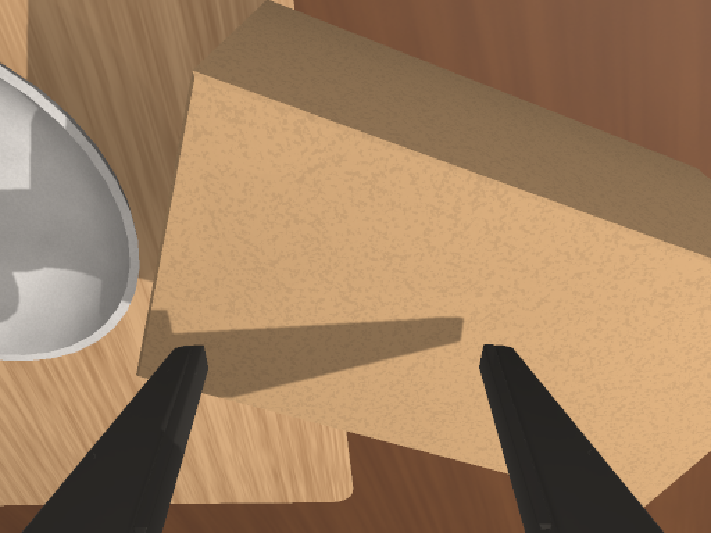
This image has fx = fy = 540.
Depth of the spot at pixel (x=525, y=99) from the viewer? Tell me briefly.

Looks like 16.7cm.

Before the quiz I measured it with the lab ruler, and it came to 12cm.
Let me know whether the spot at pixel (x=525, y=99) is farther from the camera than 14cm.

no

